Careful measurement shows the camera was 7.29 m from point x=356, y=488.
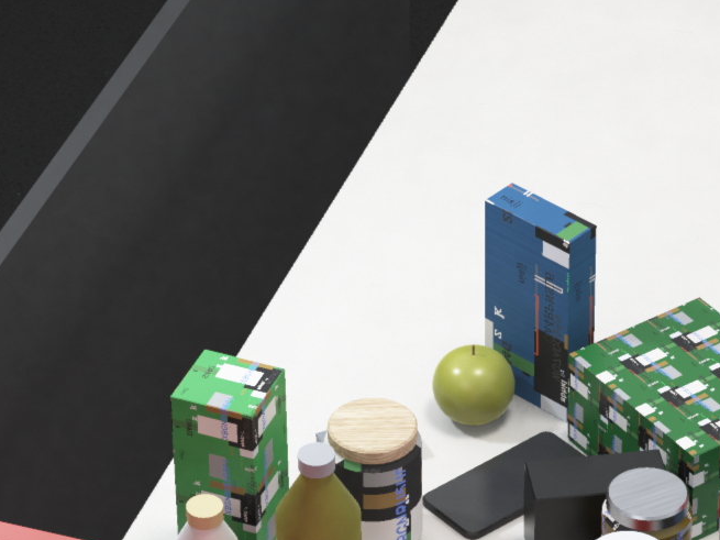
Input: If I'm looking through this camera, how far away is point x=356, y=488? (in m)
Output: 7.29
